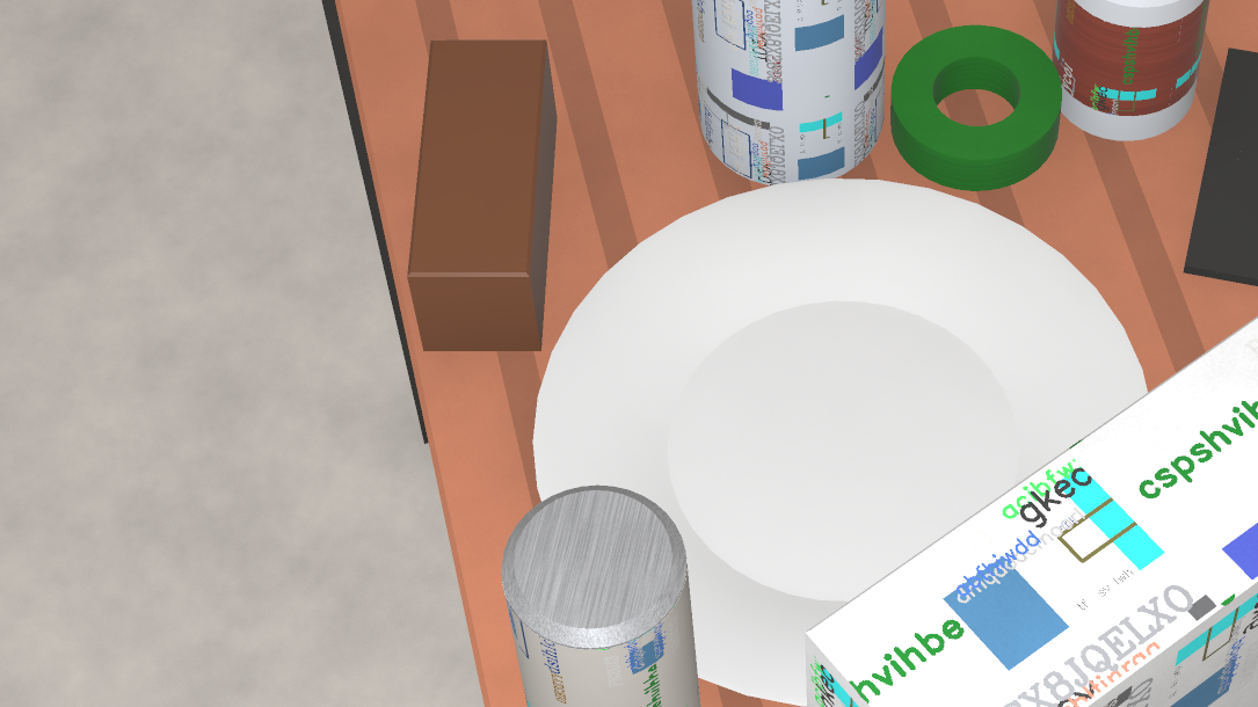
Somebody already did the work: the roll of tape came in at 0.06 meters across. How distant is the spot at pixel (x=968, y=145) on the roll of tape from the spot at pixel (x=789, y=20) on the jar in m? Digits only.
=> 0.102
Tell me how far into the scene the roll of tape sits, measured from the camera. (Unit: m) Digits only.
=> 1.039
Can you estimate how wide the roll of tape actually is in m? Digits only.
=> 0.06
